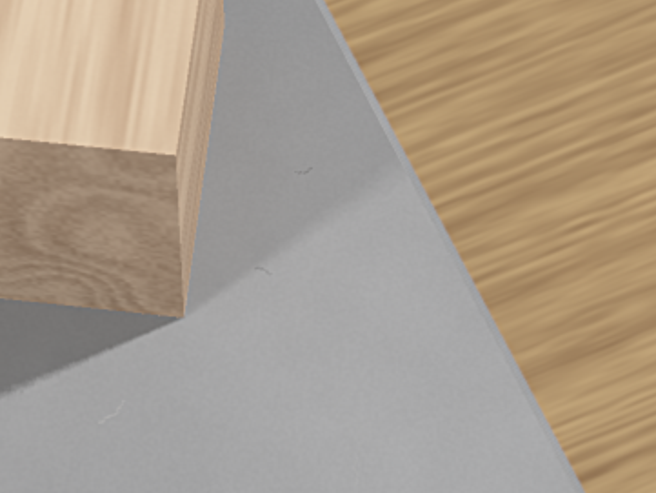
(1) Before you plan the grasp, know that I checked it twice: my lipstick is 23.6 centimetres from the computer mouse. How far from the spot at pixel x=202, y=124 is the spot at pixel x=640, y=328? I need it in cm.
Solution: About 91.8 centimetres, straight-line.
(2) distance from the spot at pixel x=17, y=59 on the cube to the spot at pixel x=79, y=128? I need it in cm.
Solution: 1.5 centimetres
